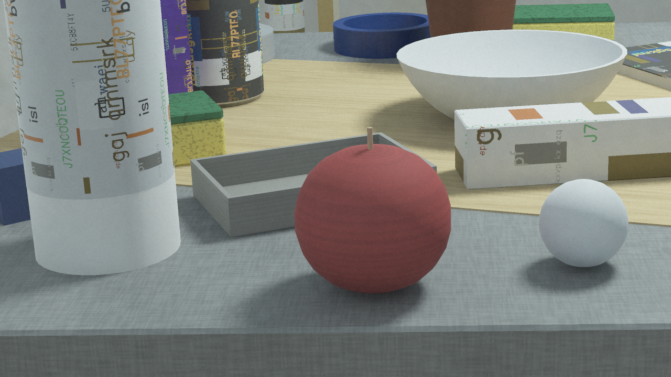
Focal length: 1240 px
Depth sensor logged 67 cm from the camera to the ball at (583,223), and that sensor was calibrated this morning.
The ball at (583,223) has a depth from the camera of 67 cm.
